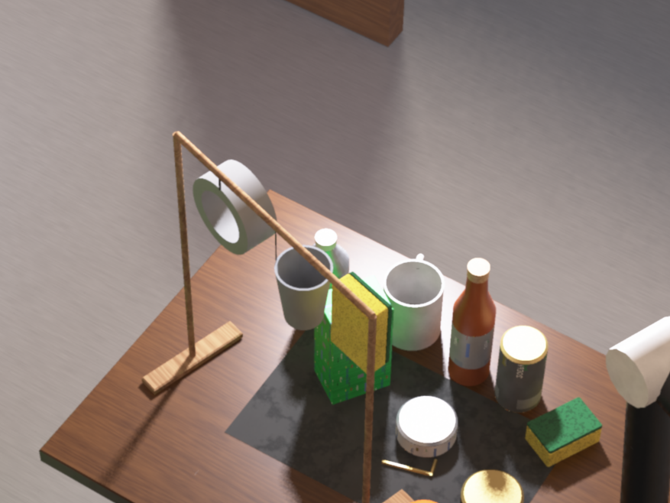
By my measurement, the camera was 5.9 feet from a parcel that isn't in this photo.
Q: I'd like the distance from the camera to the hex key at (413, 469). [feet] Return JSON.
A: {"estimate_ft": 9.4}
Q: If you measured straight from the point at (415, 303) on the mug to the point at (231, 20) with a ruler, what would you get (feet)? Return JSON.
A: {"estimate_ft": 5.6}
